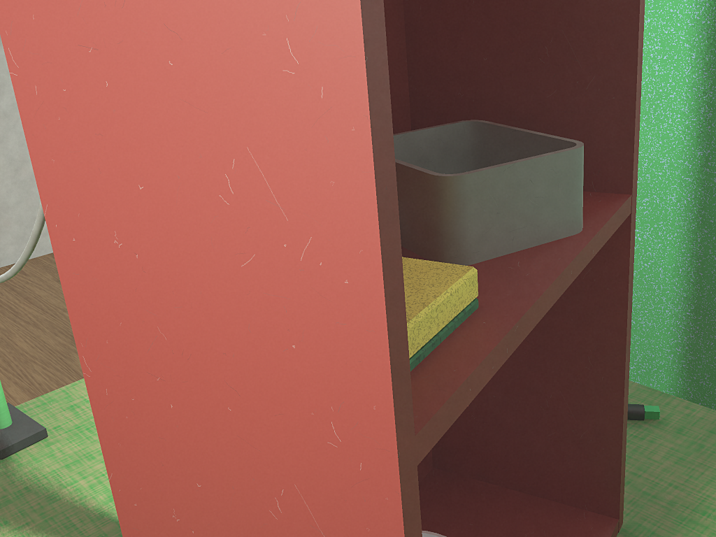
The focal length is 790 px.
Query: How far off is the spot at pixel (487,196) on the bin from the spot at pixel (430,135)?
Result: Approx. 13.6 cm
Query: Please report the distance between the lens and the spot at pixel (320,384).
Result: Approx. 31.7 cm
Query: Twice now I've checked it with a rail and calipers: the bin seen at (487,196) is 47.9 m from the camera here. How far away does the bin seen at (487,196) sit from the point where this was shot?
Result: It looks closer to 47.9 cm, so I'd double-check that 47.9 m.
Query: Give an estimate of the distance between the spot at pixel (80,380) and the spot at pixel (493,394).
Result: Approx. 60.8 cm
